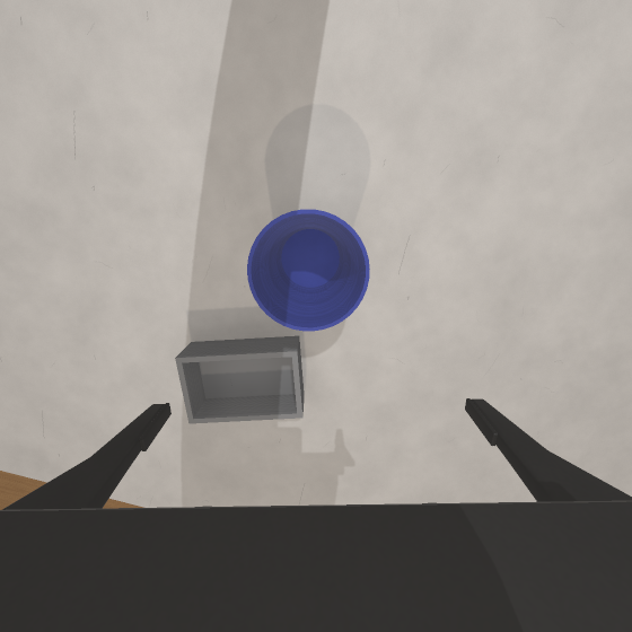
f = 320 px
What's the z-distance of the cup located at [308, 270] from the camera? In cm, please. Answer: 32.1 cm
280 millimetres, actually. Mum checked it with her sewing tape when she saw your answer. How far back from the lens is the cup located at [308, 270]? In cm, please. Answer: 28 cm
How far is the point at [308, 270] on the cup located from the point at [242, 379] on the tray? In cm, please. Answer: 12.6 cm
